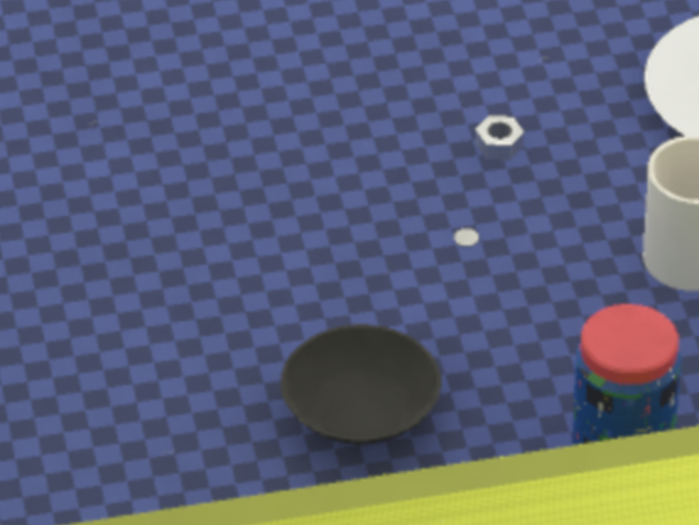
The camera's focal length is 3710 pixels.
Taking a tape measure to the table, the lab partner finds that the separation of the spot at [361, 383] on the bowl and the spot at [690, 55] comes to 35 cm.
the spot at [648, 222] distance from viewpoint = 220 cm
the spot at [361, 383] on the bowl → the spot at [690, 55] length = 35 cm
